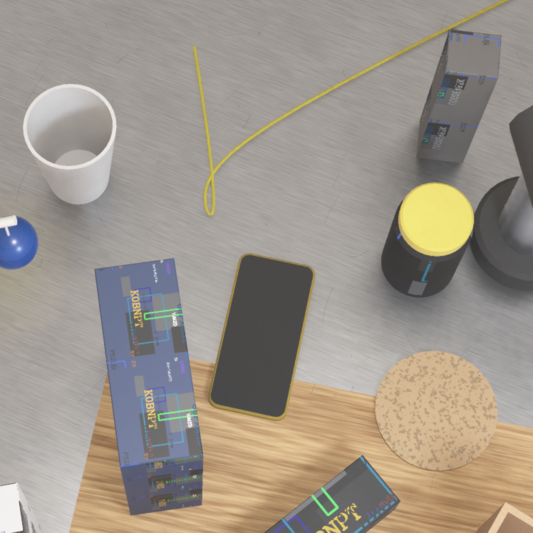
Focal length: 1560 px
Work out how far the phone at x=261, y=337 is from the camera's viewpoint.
1.348 m
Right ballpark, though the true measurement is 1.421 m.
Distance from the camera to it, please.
1.421 m
